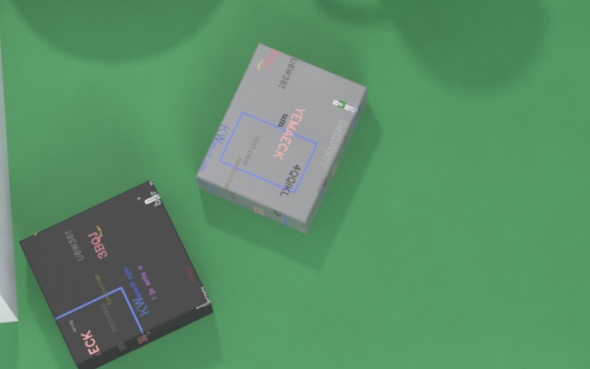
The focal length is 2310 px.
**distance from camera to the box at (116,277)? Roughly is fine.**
Relative to the camera, the box at (116,277) sits at a depth of 1.3 m.

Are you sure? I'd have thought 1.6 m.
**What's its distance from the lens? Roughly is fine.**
The distance between the lens and the box at (116,277) is 1.3 m.

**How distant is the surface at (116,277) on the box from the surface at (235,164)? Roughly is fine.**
The distance from the surface at (116,277) on the box to the surface at (235,164) is 0.1 m.

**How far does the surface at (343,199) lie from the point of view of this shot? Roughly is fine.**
The z-distance from the camera to the surface at (343,199) is 1.3 m.

